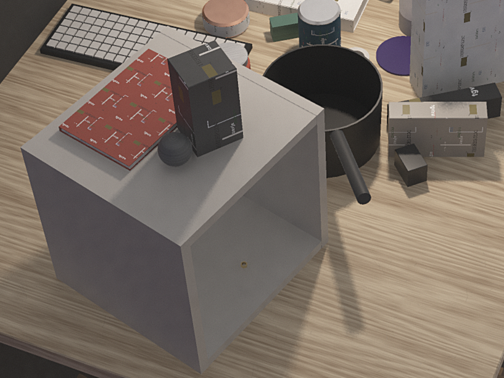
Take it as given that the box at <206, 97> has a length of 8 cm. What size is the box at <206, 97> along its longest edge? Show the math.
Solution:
Real size = 8.0 cm, as given
There's nothing to calculate: the length is 8.0 cm.
